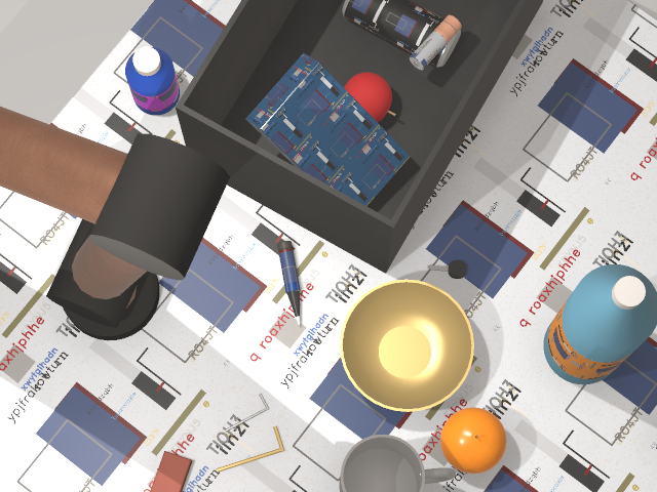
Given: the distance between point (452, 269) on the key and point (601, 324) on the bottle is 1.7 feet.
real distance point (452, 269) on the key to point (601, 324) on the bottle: 1.7 feet.
